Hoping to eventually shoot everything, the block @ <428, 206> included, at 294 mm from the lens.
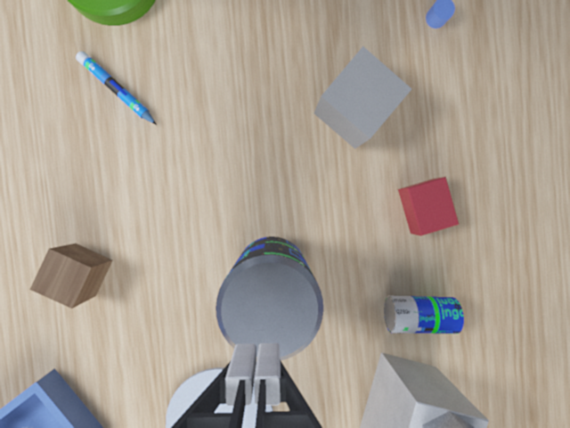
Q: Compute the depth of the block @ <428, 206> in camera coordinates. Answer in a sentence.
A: The camera sees the block @ <428, 206> at a depth of 300 mm.
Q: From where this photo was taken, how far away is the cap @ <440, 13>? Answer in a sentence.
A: Relative to the camera, the cap @ <440, 13> sits at a depth of 304 mm.
